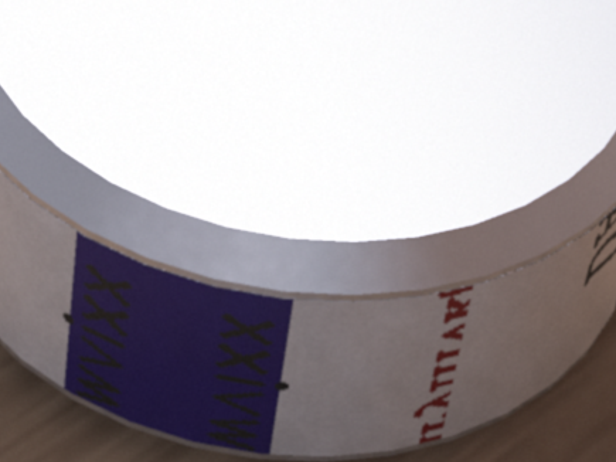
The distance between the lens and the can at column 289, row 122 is 334 mm.
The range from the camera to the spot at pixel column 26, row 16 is 341 mm.
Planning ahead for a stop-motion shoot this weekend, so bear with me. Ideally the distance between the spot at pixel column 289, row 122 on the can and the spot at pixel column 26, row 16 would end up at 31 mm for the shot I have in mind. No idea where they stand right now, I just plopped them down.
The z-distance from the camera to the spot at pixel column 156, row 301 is 327 mm.
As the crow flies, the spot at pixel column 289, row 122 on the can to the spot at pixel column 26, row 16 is 32 mm.
